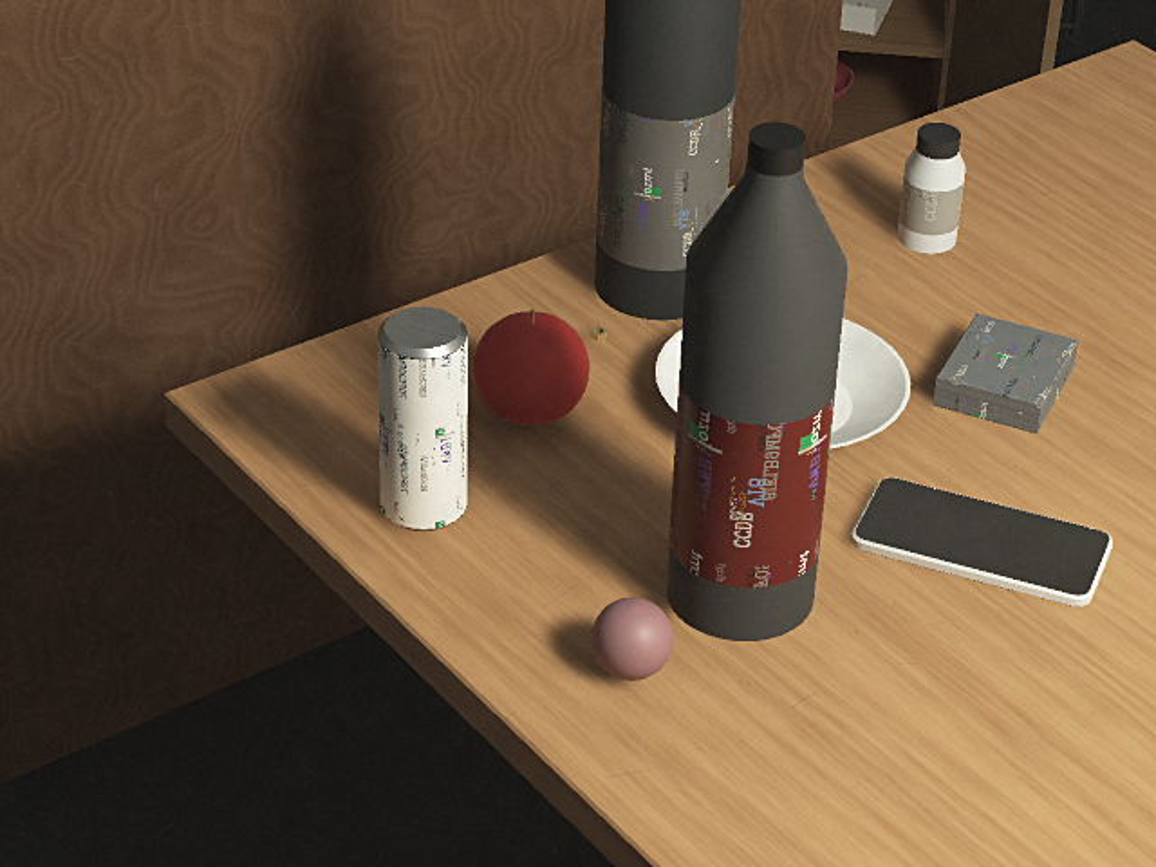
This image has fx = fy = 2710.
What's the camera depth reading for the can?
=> Around 1.59 metres
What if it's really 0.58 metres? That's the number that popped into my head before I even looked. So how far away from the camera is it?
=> Around 1.59 metres
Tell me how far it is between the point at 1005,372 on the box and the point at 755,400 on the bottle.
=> Around 0.34 metres
